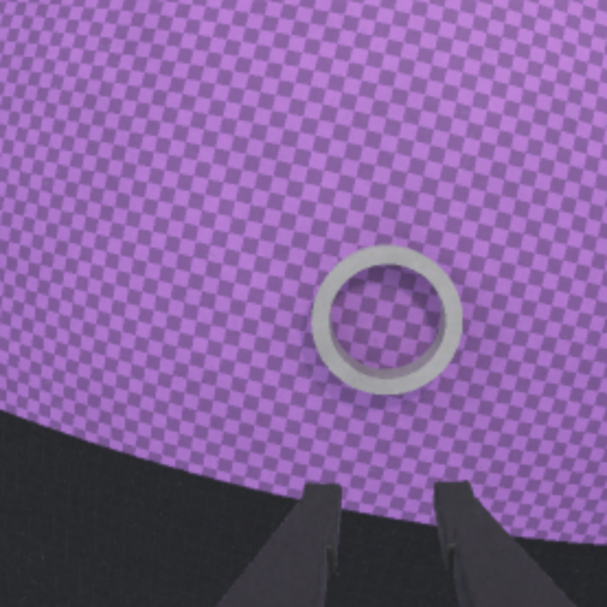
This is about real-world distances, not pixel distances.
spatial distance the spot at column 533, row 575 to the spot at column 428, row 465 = 319 mm
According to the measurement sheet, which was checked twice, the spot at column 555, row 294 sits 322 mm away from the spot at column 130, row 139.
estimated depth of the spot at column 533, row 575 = 101 mm
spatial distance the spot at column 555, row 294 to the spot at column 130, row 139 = 322 mm
